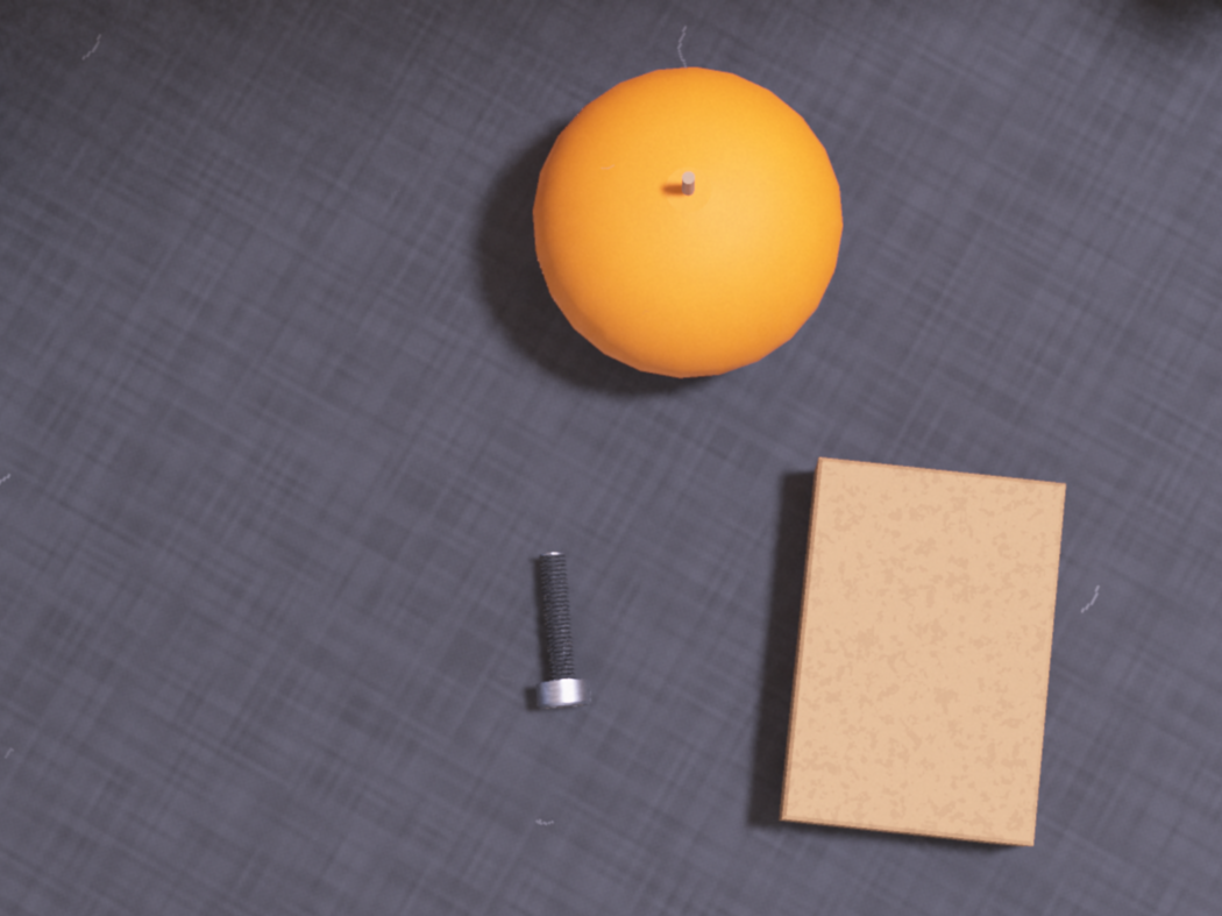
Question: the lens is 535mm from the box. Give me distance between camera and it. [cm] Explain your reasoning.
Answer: Depth ≈ 53.5 cm (given)
So the depth is 53.5 cm.
